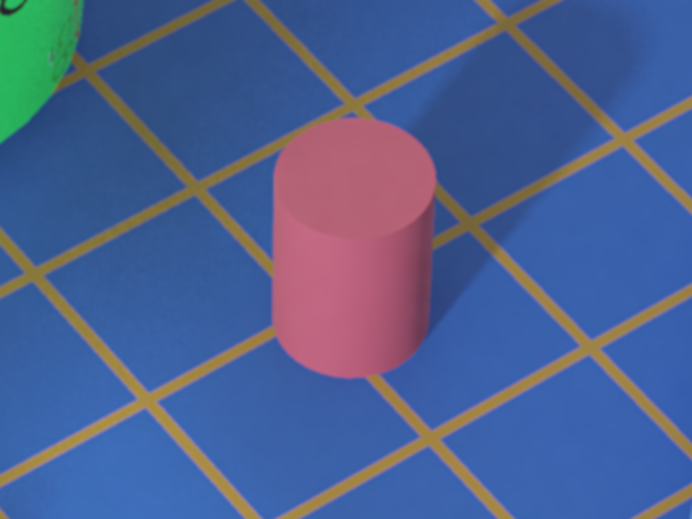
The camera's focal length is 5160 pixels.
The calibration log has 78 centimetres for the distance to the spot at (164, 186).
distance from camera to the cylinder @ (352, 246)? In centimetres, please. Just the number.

73.4

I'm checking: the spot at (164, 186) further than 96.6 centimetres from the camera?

no

